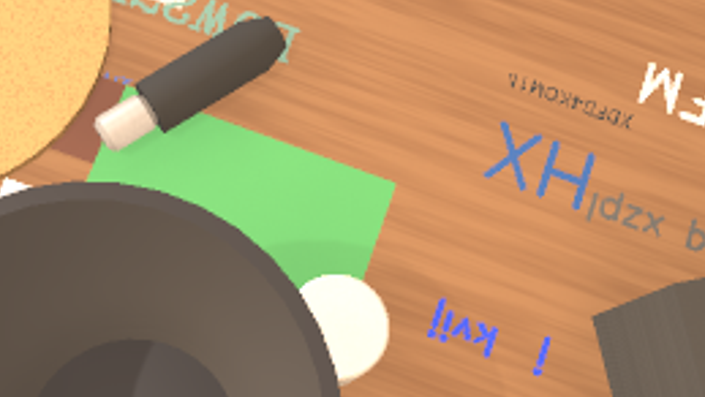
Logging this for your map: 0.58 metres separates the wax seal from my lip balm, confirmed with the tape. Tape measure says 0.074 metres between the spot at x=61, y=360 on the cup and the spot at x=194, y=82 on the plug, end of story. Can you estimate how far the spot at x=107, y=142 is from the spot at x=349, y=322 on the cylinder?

around 0.076 metres

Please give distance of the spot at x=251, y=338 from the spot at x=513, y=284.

around 0.097 metres

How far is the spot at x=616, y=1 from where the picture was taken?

around 0.324 metres

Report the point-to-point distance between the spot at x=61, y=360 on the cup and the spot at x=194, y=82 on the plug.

0.074 metres

